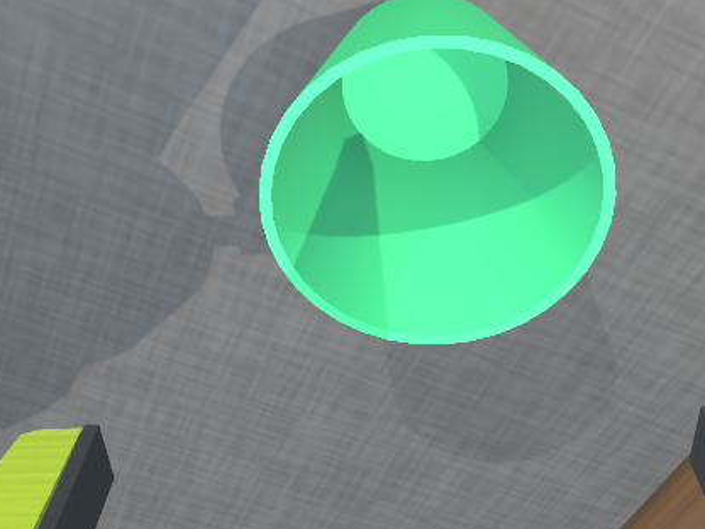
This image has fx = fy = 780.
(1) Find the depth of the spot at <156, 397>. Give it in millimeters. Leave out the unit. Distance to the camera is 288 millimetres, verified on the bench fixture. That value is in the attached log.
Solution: 288
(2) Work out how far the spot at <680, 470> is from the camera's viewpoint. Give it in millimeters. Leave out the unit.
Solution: 329
